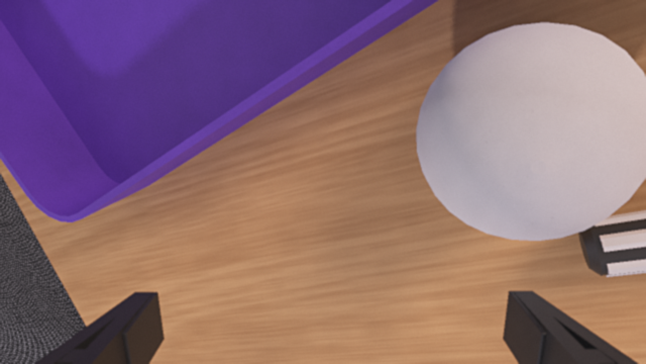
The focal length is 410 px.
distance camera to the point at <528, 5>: 14.6 cm
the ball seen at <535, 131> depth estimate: 9.9 cm
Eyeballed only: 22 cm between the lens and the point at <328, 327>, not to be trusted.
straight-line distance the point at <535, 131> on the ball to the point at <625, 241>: 7.7 cm
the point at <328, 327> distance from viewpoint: 22.7 cm
